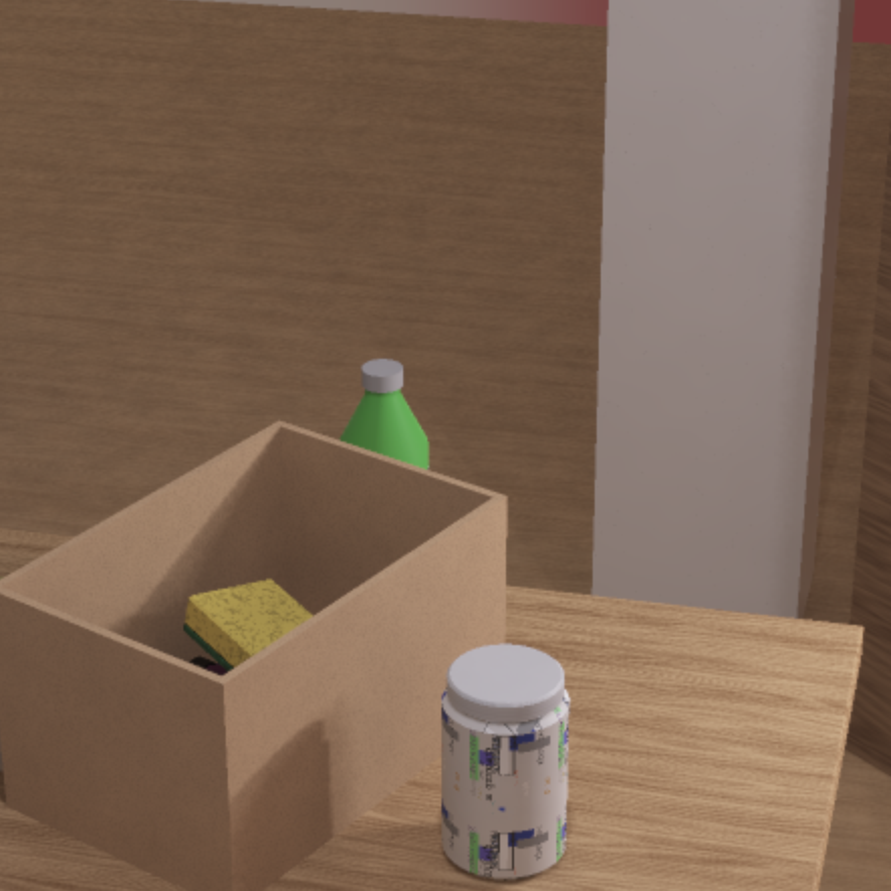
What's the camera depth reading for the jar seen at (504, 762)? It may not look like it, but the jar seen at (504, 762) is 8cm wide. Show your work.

Real size = 8.0 cm (from the question)
Opposite edges: (442, 762), (567, 762)
Apparent size = 567 - 442 = 125 px
Focal length ≈ 2680 px
Depth = focal length · real size / apparent size = 2680 · 8.0 / 125 = 171.5 cm
